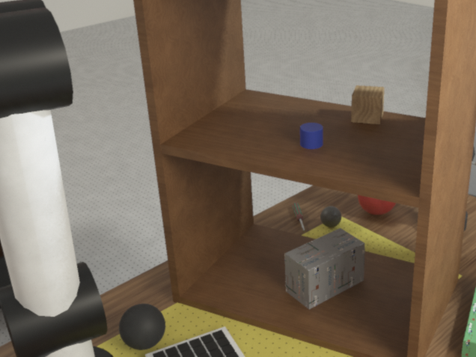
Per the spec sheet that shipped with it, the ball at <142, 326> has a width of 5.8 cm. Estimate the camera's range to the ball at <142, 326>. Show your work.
True size = 5.8 cm, as given
Opposite edges: (119, 327), (165, 327)
Apparent size = 165 − 119 = 46 px
Focal length ≈ 670 px
Distance = focal length × true size / apparent size = 670 × 5.8 / 46 = 84.5 cm
